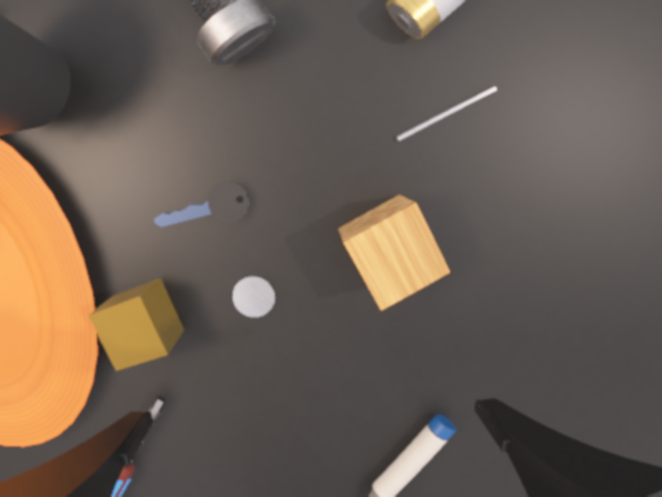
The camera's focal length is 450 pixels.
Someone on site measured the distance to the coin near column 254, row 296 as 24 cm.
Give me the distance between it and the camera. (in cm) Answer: 24 cm
